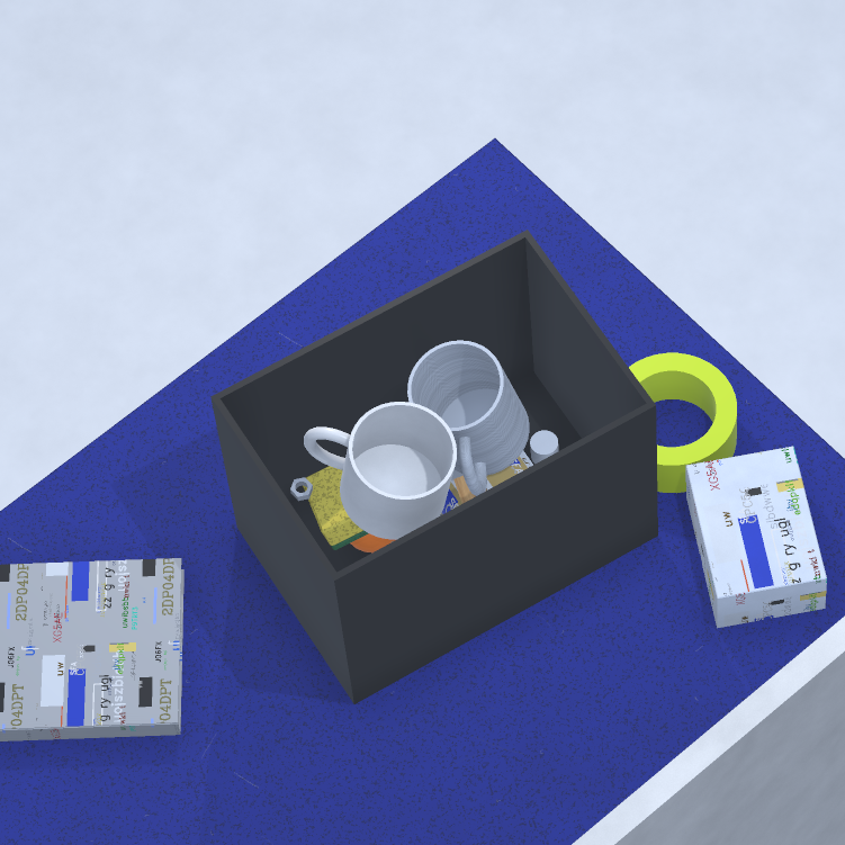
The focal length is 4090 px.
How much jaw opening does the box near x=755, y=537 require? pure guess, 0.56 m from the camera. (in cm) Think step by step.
Distance from the camera ≈ 343.4 cm
Opposite edges: (698, 550), (812, 523)
Apparent size = √((812 − 698)² + (550 − 523)²) = 117 px
Physical size = distance from the camera × apparent size ÷ focal length = 343.4 × 117 ÷ 4090 = 9.8 cm
